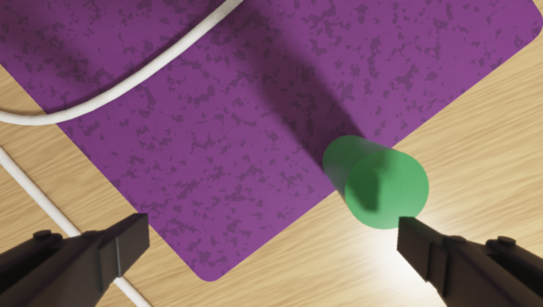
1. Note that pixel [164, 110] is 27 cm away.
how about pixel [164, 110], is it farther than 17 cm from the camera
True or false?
True.
